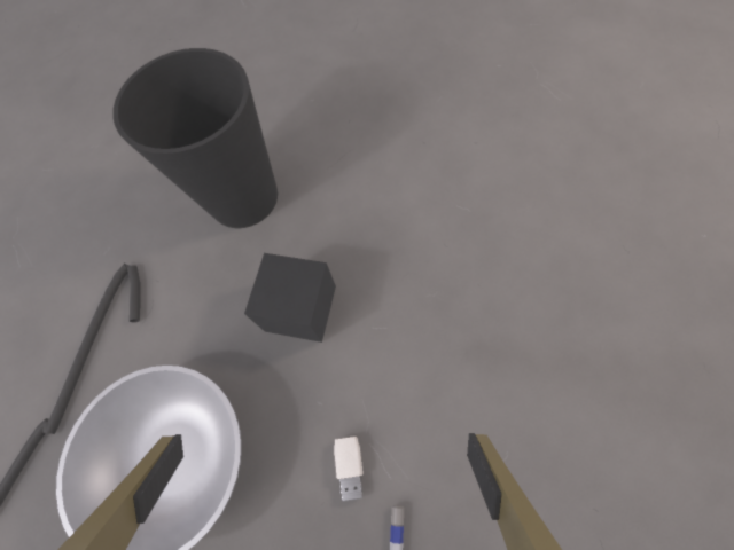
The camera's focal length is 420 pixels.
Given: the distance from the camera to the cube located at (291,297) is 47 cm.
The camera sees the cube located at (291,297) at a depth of 47 cm.
